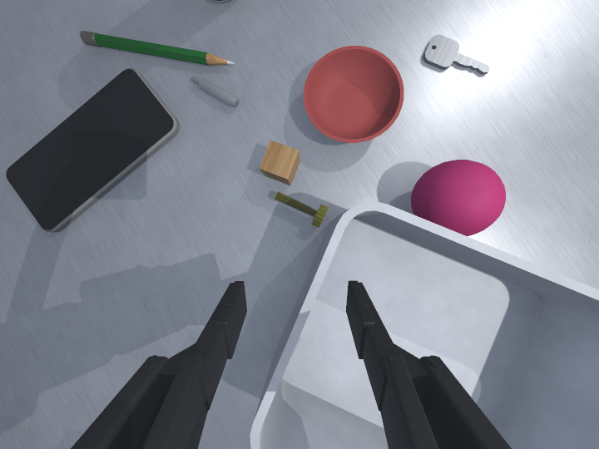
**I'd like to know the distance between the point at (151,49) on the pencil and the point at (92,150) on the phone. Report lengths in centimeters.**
Approx. 10.8 centimetres

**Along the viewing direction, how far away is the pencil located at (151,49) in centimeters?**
Approx. 20 centimetres

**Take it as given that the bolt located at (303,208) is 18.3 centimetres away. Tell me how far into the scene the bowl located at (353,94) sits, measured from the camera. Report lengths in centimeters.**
Approx. 19.3 centimetres

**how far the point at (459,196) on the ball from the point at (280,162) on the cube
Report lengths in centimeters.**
Approx. 12.5 centimetres

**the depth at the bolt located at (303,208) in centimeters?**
18.3 centimetres

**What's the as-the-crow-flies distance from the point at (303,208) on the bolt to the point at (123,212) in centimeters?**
Approx. 17 centimetres

